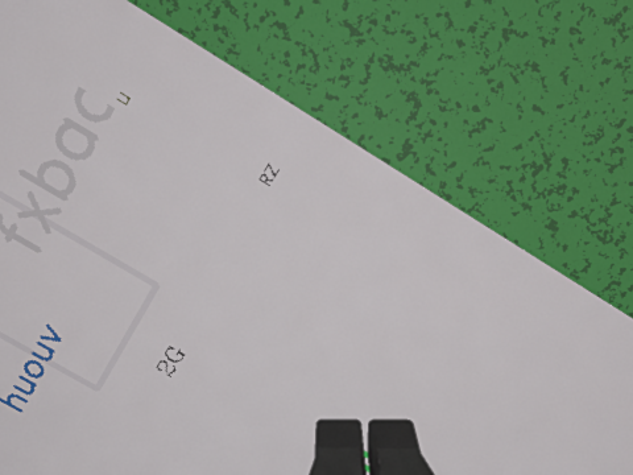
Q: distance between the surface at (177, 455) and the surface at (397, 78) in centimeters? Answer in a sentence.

That's roughly 12.1 cm.

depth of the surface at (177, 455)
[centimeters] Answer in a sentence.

I'd estimate 17.7 cm.

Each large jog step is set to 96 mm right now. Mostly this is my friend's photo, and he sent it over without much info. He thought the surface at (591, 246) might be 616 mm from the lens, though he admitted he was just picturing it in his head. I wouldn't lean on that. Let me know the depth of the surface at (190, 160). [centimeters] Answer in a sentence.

I'd say 15.4 cm.

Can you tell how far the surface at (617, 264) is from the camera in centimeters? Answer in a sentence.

It's roughly 15.6 cm from the lens.

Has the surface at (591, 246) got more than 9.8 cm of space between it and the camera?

yes

